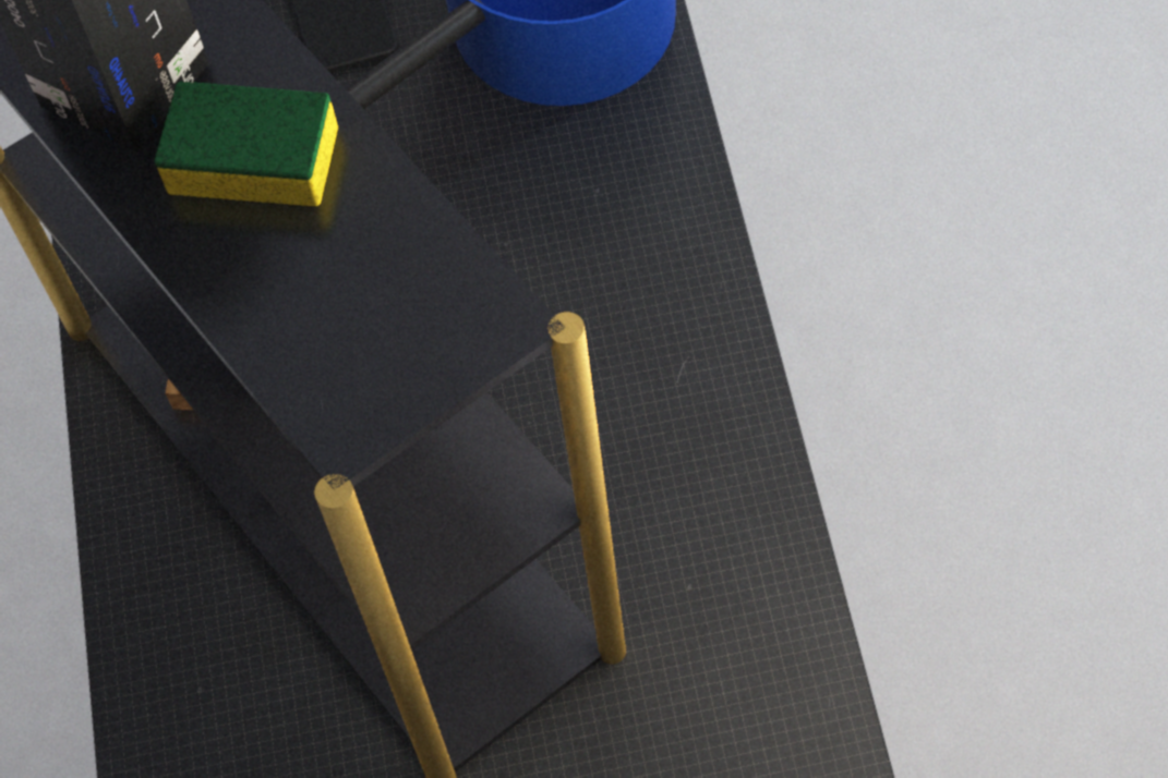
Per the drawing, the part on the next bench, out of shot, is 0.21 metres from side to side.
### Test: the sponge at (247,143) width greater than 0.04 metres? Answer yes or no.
yes

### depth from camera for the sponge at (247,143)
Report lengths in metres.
Roughly 1.22 metres from the viewpoint.

